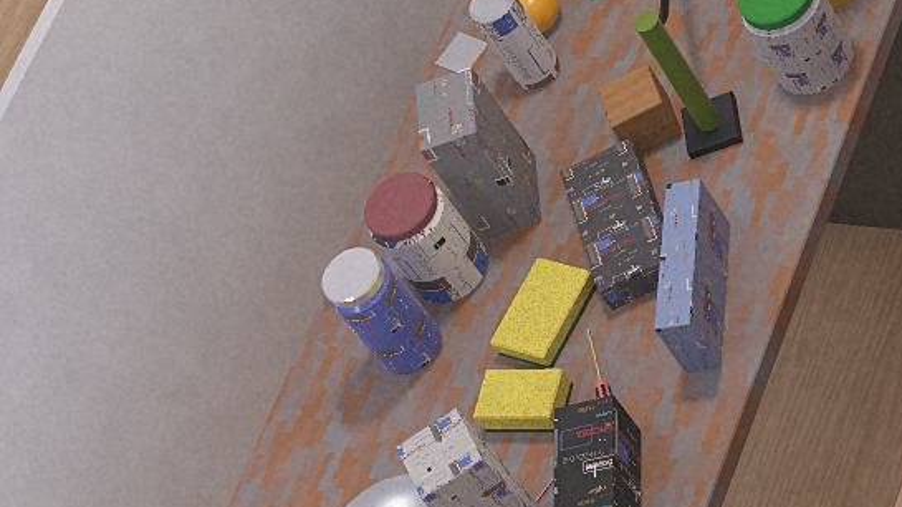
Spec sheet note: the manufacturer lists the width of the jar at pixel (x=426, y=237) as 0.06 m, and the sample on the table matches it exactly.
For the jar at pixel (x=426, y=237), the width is 0.06 m.
